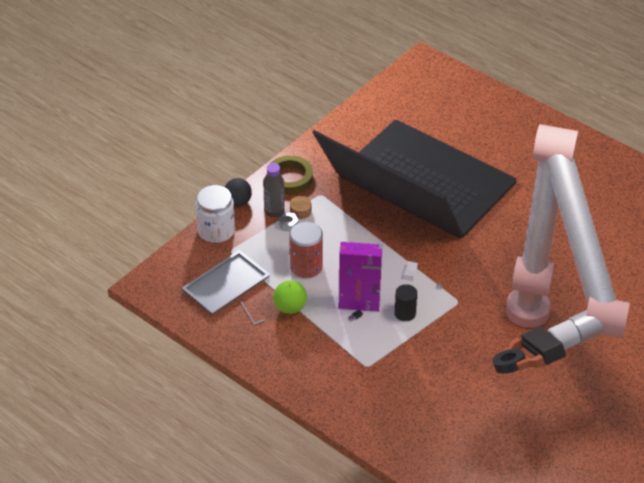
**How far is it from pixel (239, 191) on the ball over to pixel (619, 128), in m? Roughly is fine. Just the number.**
1.8

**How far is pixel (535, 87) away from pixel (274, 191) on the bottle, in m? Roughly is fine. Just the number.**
1.8

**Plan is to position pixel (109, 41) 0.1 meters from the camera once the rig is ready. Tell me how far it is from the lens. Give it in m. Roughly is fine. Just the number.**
5.2

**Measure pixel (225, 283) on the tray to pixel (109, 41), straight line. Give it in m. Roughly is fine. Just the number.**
2.1

